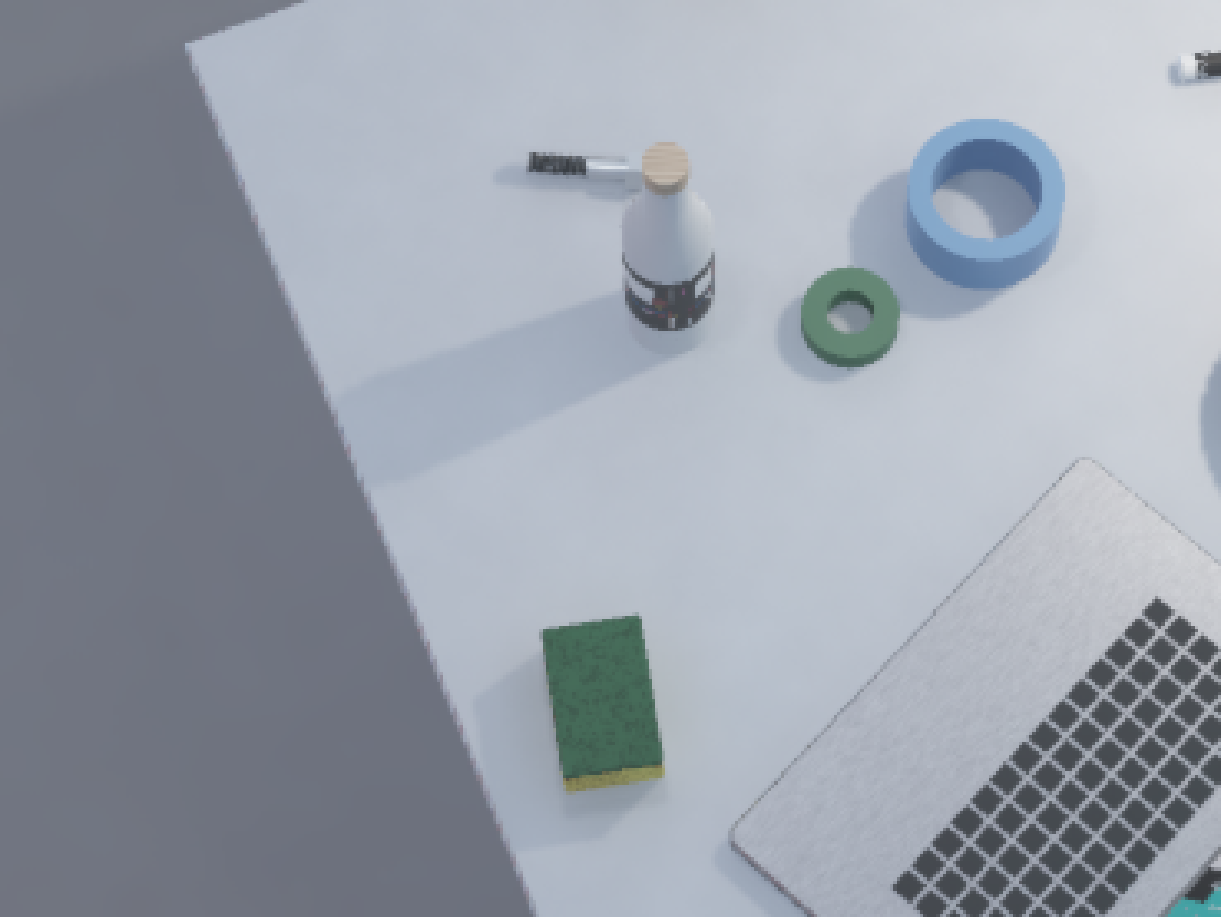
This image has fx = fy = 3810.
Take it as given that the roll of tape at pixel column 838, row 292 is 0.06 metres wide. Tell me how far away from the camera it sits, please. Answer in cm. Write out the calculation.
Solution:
Physical size = 6.0 cm (your figure)
Edge pixels: (802, 317), (898, 317)
Size in the image = 898 - 802 = 96 px
Distance = focal length · physical size / size in the image = 3810 · 6.0 / 96 = 238.1 cm
